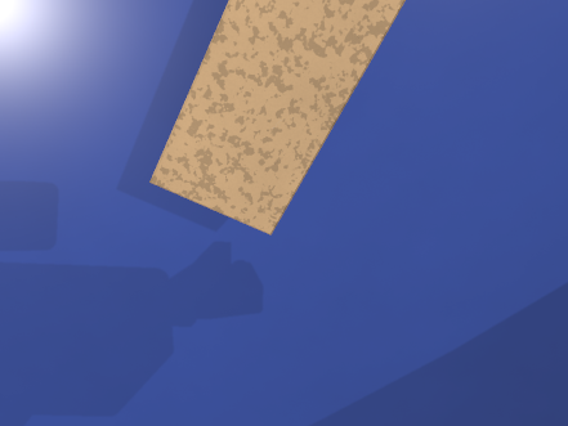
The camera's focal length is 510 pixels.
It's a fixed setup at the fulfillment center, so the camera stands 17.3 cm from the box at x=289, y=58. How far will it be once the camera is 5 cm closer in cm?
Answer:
12.3 cm
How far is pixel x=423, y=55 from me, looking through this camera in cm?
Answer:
around 23.8 cm
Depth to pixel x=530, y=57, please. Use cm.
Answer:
around 24 cm
